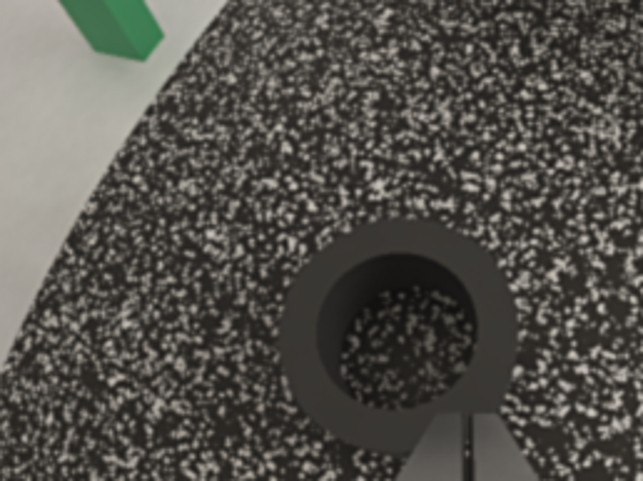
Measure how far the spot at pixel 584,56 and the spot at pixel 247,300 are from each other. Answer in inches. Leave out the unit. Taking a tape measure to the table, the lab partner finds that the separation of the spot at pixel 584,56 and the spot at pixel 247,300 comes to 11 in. 11
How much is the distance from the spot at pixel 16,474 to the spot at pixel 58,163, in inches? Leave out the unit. 64.9
